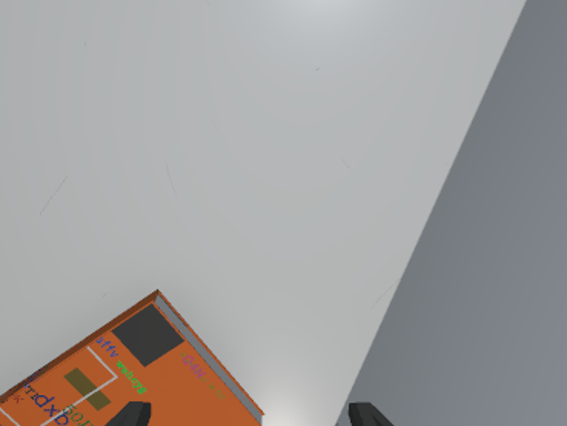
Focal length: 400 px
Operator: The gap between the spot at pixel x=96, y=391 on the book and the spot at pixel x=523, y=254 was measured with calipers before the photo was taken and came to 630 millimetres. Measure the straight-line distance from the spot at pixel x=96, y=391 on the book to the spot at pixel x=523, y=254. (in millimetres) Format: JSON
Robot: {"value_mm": 630}
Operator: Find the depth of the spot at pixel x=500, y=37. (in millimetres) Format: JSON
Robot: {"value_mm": 254}
